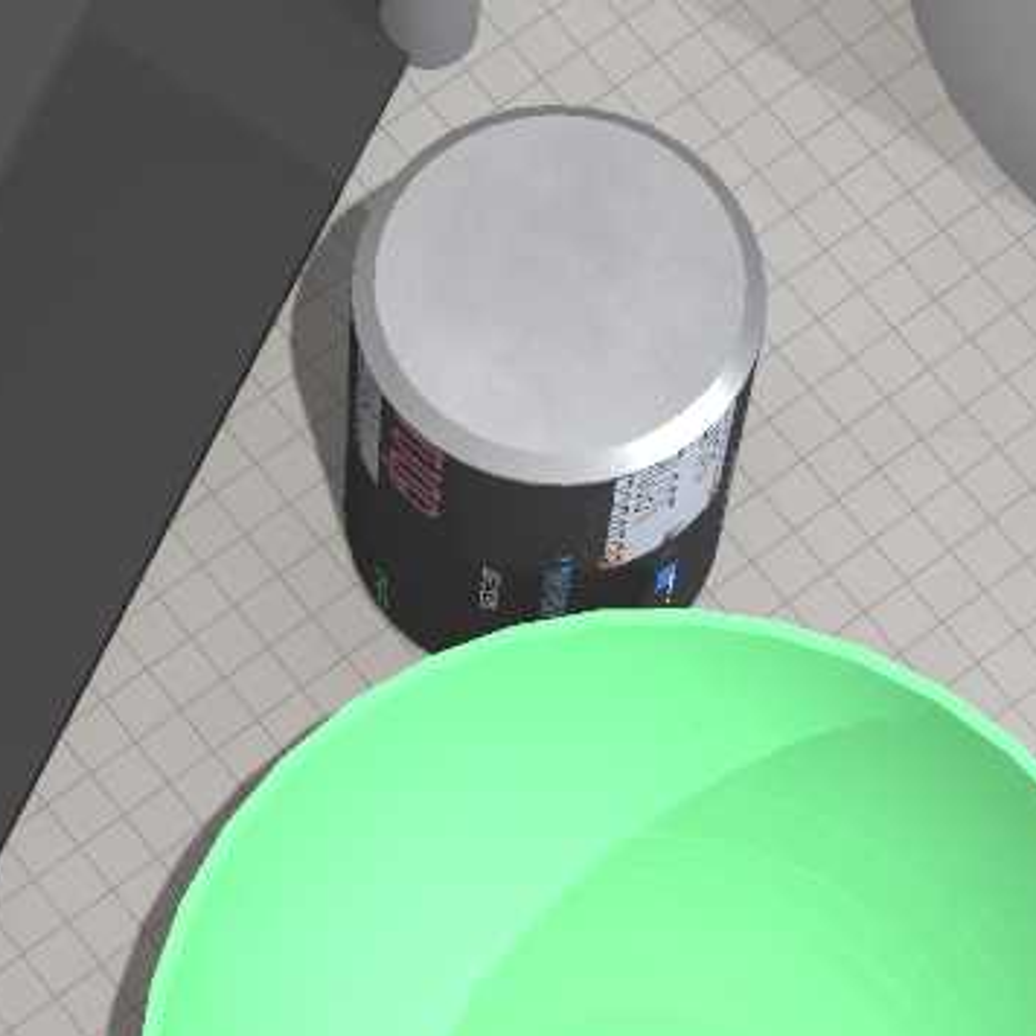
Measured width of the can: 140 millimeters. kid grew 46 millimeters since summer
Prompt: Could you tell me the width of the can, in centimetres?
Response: 14 cm wide.

